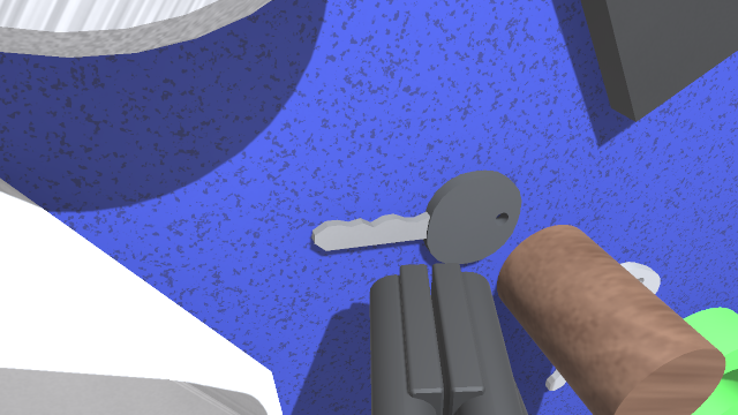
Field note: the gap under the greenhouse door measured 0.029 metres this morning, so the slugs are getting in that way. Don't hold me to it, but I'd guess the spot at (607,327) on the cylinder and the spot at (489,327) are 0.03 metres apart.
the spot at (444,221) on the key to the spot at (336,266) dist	0.03 metres
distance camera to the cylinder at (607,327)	0.13 metres
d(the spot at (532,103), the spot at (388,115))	0.04 metres
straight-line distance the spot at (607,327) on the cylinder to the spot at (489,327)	0.04 metres
